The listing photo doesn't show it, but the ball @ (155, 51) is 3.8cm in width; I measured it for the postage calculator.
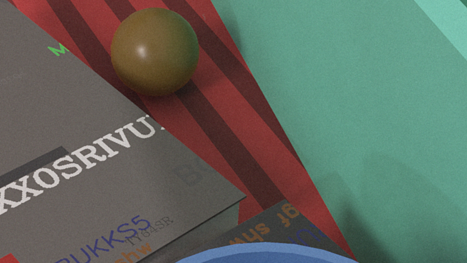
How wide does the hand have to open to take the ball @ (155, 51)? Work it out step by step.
Physical span = 3.8 cm (as stated)
No estimate is needed, so the answer is 3.8 cm.
